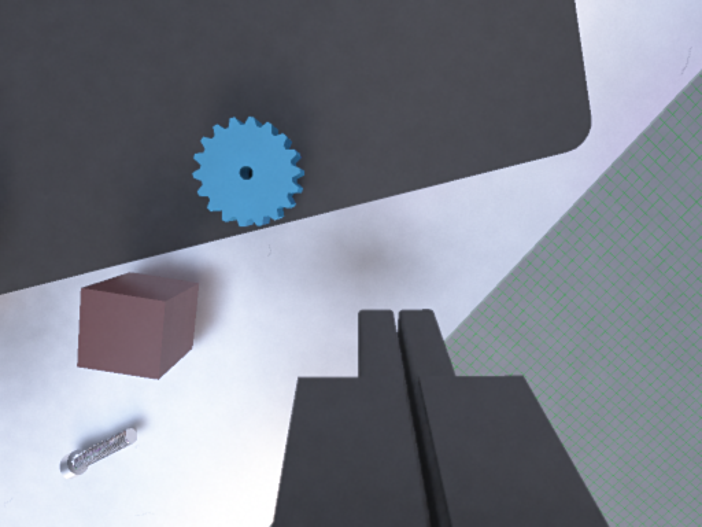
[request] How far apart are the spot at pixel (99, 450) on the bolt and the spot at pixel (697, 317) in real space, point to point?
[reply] about 130.1cm
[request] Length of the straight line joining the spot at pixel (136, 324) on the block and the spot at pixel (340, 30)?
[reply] about 15cm
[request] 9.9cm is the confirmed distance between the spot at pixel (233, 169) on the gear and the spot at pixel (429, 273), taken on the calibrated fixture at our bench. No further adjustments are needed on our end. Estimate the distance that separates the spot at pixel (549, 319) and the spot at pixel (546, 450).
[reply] about 106.2cm
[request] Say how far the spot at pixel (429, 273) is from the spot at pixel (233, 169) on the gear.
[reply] 9.9cm
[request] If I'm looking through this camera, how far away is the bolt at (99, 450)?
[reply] about 19cm
